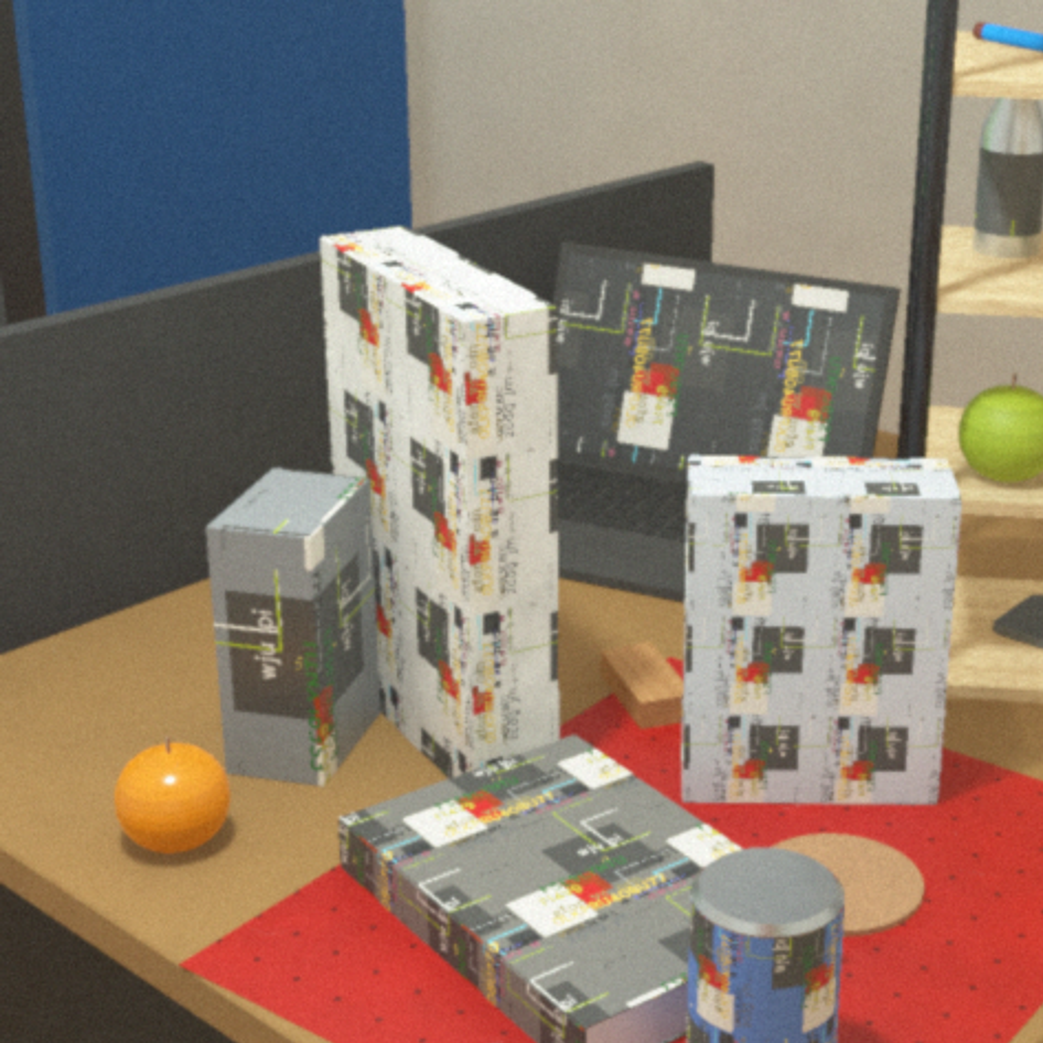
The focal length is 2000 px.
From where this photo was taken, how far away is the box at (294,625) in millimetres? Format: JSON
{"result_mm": 1199}
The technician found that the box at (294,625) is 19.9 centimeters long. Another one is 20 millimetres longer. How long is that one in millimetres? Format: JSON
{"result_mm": 219}
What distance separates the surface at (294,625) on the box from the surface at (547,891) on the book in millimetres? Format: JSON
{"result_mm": 250}
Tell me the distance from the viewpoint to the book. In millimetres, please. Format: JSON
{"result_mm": 1105}
